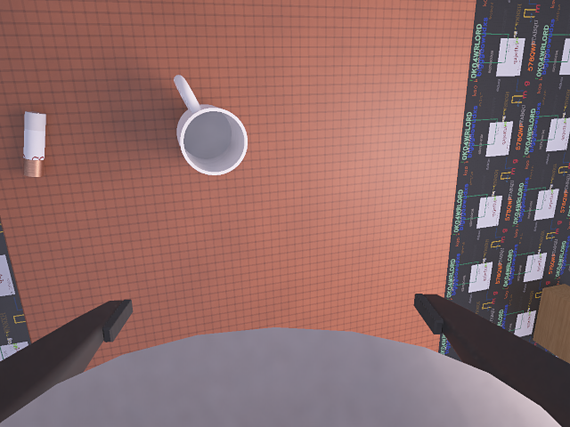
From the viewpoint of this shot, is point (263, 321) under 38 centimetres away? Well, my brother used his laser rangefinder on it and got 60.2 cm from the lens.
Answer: No.
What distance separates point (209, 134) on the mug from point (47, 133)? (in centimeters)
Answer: About 17.8 centimetres.
